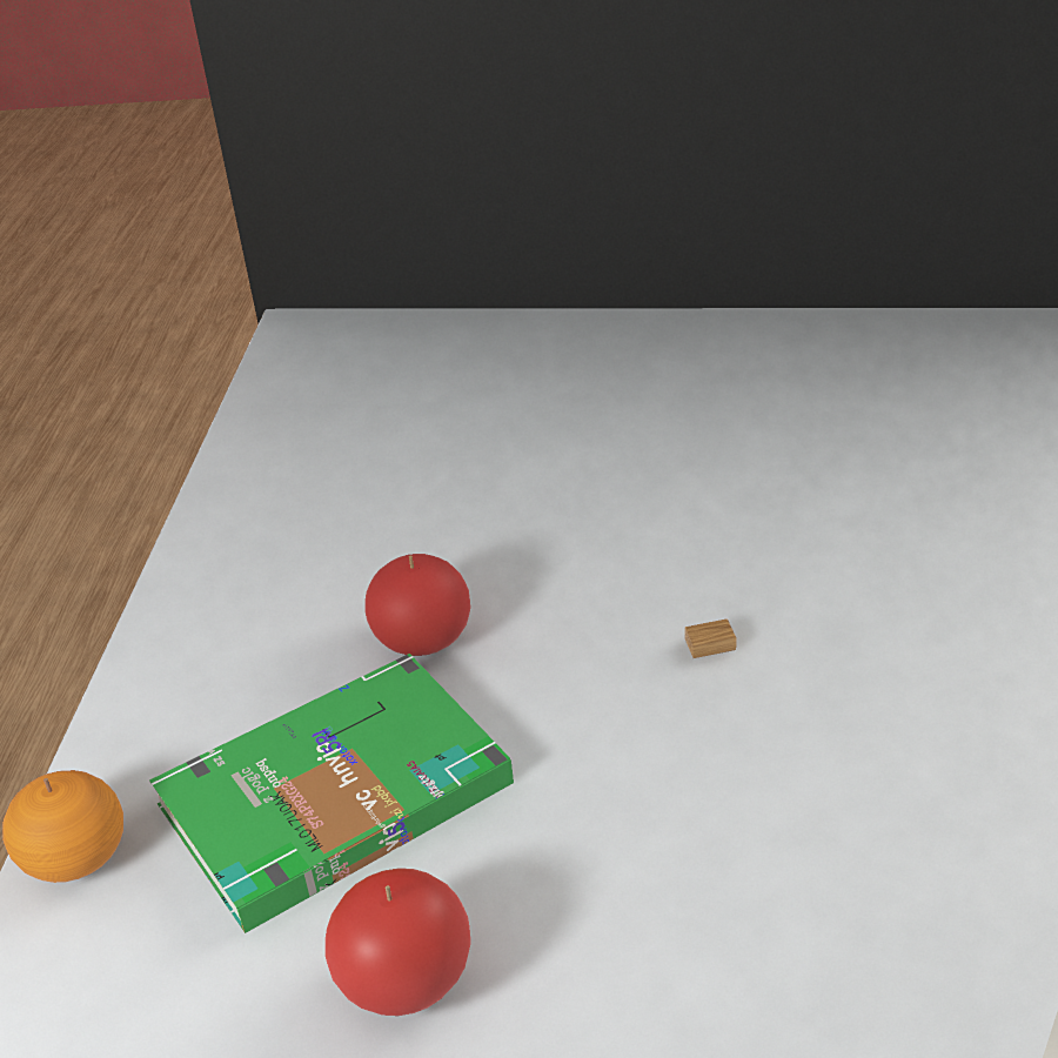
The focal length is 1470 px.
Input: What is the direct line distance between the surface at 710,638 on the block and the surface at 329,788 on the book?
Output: 11.6 inches
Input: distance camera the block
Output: 43 inches
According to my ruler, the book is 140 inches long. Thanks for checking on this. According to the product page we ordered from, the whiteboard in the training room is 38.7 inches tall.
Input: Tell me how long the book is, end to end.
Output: Roughly 7.8 inches. The 140 inches figure must have the wrong number or unit.
